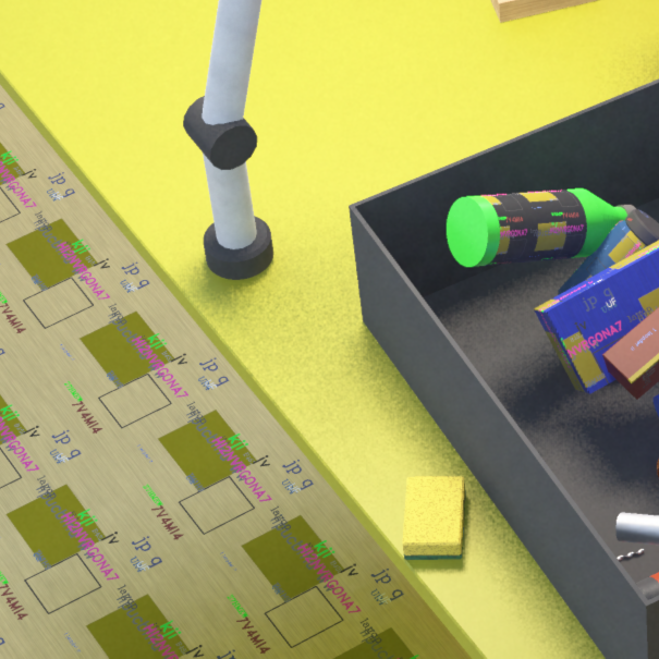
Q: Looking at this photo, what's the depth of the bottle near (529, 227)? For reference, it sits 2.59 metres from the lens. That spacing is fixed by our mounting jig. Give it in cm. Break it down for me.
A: Distance ≈ 259.0 cm (from the question)
No estimate is needed, so the answer is 259.0 cm.
